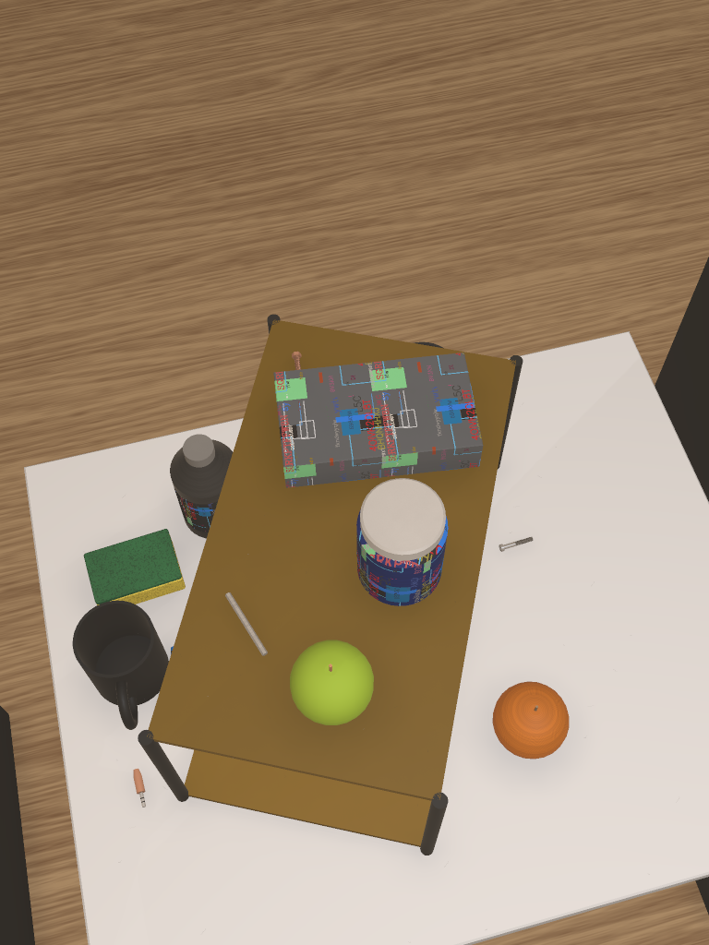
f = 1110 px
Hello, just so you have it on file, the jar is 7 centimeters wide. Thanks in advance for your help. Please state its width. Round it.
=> 7 centimeters
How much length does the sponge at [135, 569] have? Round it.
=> 9 centimeters
